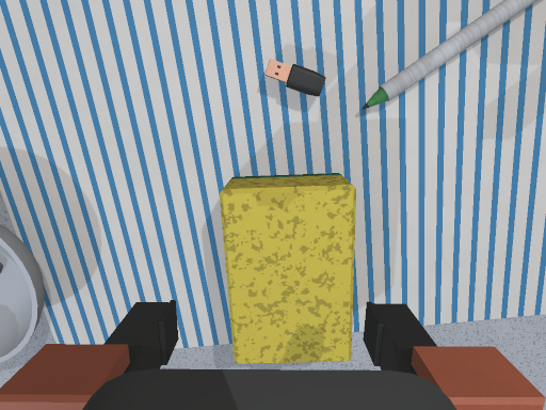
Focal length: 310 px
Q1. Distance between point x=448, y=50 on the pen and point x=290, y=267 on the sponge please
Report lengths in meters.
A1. They're about 0.135 meters apart.

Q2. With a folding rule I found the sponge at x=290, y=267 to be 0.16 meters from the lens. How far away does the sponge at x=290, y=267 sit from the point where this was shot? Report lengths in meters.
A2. It's 0.16 meters away.

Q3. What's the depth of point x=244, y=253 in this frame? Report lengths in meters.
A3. The depth is 0.158 meters.

